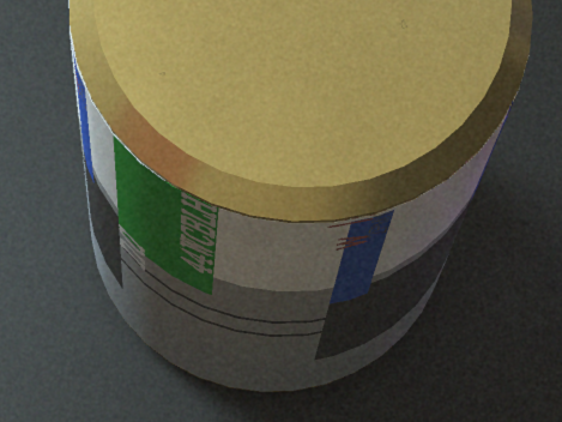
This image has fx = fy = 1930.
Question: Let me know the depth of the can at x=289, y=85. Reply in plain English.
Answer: That's 299 mm.

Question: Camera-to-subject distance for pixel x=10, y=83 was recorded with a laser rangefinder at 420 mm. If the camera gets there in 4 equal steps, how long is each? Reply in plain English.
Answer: That would be 105 mm.

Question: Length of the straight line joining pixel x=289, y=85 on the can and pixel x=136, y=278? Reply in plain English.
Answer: It comes to 74 mm.

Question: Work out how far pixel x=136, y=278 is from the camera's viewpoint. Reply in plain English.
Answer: That's 362 mm.

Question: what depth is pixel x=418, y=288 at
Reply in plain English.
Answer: The depth is 366 mm.

